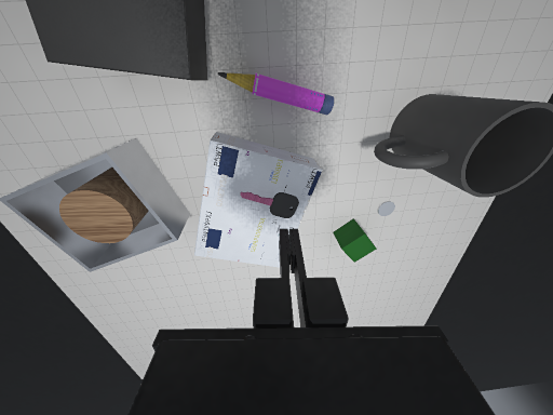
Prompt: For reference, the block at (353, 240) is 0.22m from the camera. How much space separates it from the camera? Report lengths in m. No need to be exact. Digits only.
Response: 0.22

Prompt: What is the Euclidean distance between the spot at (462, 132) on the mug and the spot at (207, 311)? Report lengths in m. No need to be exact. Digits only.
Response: 0.34

